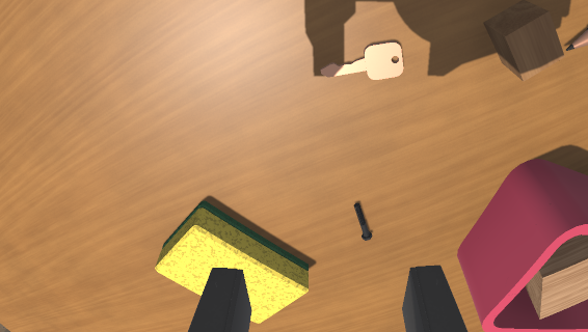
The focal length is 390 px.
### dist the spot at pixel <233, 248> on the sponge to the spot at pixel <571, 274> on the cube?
21.6 centimetres

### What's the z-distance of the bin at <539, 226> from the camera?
18.6 centimetres

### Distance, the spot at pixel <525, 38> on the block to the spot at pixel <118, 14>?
20 centimetres

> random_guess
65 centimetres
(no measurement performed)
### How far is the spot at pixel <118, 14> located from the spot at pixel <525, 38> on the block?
20 centimetres

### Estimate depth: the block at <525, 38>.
15.1 centimetres

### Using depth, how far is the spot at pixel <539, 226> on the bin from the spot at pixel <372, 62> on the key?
13 centimetres

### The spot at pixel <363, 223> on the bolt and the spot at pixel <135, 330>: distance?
25.9 centimetres

